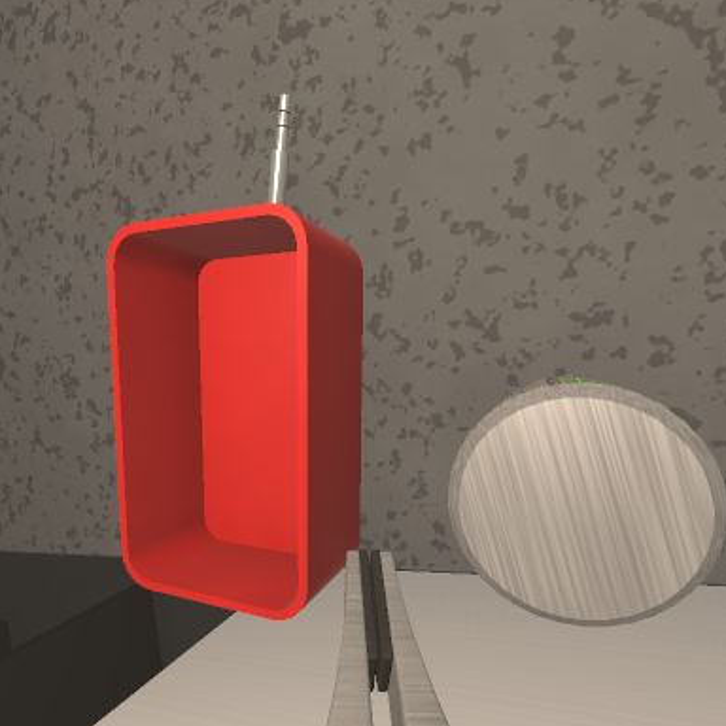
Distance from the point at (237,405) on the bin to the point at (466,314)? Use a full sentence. The Euclidean distance from the point at (237,405) on the bin to the point at (466,314) measures 5.9 inches.
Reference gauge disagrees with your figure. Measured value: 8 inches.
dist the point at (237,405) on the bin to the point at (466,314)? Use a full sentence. The point at (237,405) on the bin and the point at (466,314) are 8 inches apart.
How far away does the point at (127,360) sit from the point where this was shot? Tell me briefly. The depth of the point at (127,360) is 13.8 inches.
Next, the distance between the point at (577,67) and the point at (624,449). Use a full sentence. The straight-line distance between the point at (577,67) and the point at (624,449) is 10.3 inches.
